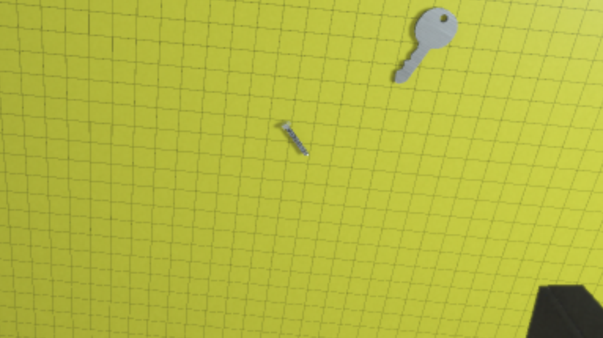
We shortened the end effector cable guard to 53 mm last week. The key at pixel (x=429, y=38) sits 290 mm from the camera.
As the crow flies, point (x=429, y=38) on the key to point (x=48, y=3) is 157 mm.
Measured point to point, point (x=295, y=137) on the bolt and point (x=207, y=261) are 80 mm apart.
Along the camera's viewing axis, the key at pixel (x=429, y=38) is 290 mm out.
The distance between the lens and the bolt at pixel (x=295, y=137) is 306 mm.
